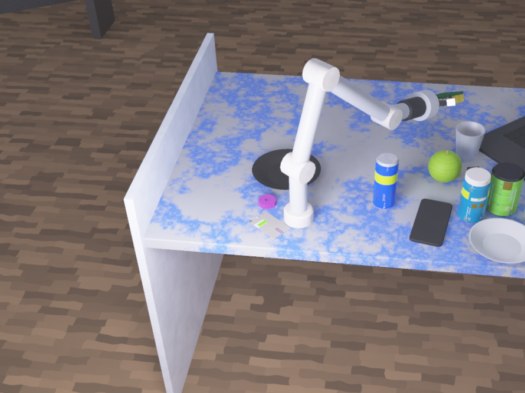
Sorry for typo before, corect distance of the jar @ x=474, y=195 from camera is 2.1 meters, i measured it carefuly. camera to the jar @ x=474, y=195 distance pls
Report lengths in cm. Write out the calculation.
Distance ≈ 210.0 cm (given)
No estimate is needed, so the answer is 210.0 cm.
